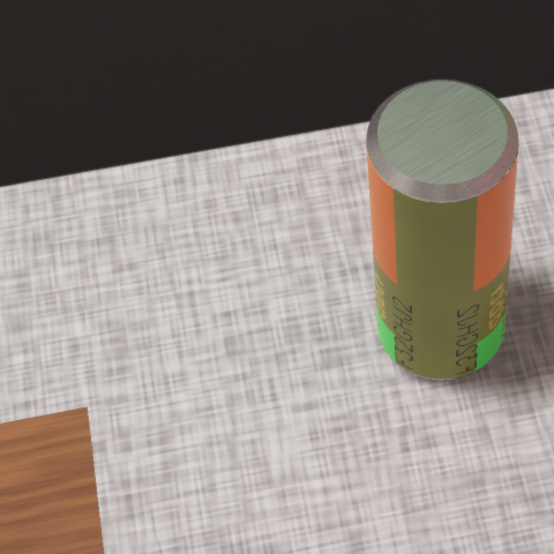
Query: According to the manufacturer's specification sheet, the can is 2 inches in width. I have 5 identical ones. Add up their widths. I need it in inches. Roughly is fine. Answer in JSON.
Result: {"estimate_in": 10}
